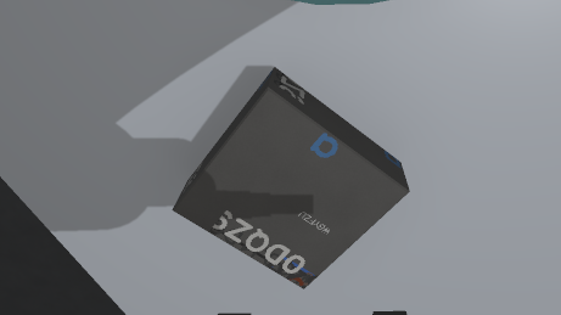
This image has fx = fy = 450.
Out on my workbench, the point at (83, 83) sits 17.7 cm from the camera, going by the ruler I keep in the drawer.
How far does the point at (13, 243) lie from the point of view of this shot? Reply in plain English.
The depth is 106 cm.

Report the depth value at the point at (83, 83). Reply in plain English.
The depth is 17.7 cm.

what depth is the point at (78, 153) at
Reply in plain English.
Depth: 19.2 cm.

